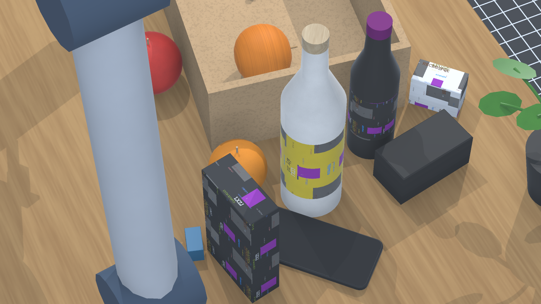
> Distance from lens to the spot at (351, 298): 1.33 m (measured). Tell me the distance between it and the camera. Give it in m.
1.33 m
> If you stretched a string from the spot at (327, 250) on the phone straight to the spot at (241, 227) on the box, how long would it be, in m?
0.14 m
